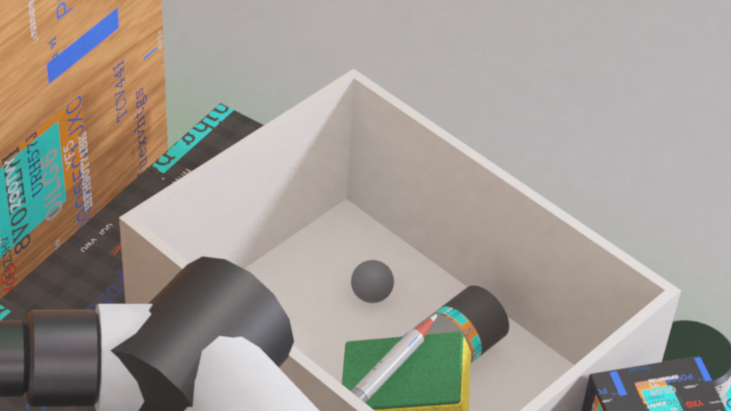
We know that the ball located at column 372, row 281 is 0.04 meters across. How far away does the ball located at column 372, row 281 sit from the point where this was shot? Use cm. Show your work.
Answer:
Real size: about 4.0 cm (given)
Edge pixels: (351, 281), (394, 281)
Apparent size = 394 - 351 = 43 px
Focal length: about 1740 px
Depth = focal length * real size / apparent size = 1740 * 4.0 / 43 = 161.9 cm
